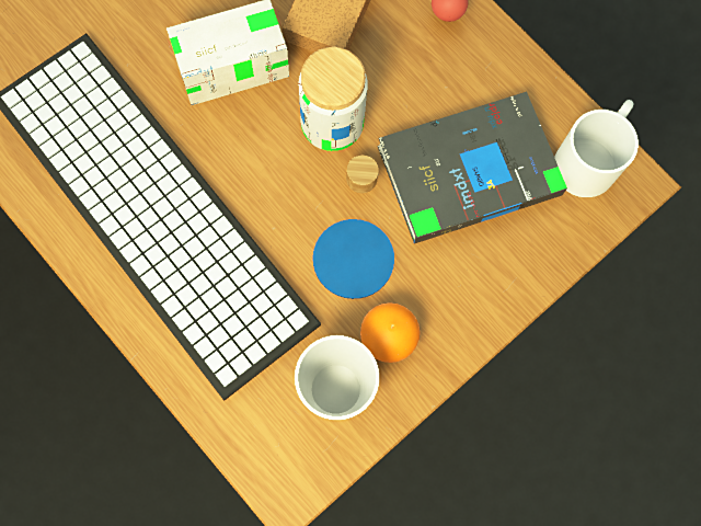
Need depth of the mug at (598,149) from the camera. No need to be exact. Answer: About 109 centimetres.
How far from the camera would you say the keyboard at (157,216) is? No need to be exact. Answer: About 105 centimetres.
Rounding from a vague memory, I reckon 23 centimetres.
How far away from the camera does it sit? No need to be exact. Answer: About 105 centimetres.
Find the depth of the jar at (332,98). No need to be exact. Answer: About 97 centimetres.
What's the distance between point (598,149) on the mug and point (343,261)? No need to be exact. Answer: About 32 centimetres.
